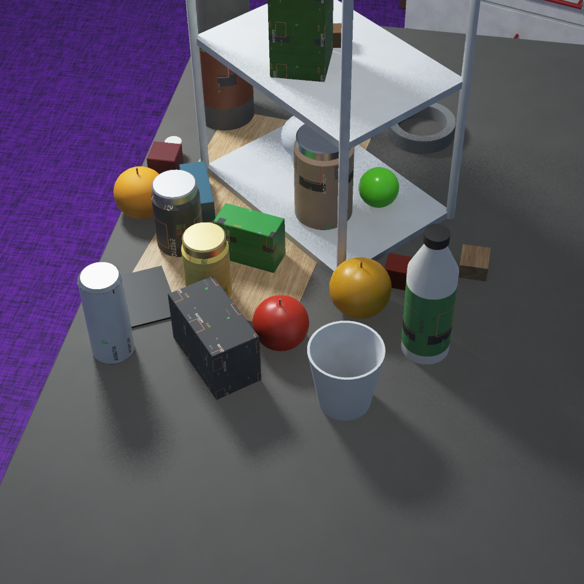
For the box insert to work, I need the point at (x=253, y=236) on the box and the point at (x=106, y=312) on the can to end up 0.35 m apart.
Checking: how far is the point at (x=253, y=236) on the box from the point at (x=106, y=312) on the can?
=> It's about 0.24 m.
